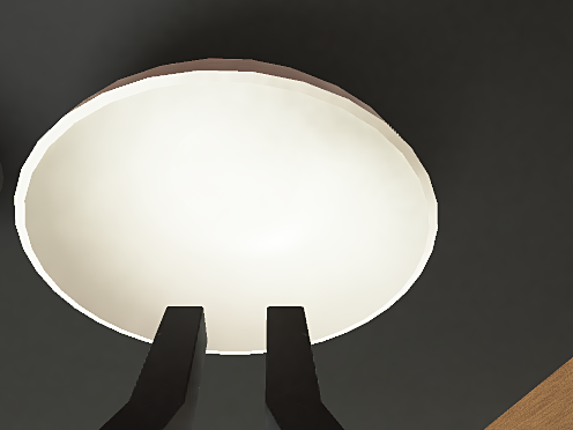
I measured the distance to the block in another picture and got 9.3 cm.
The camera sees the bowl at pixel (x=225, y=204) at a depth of 21 cm.
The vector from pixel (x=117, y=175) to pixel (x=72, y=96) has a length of 3.5 cm.
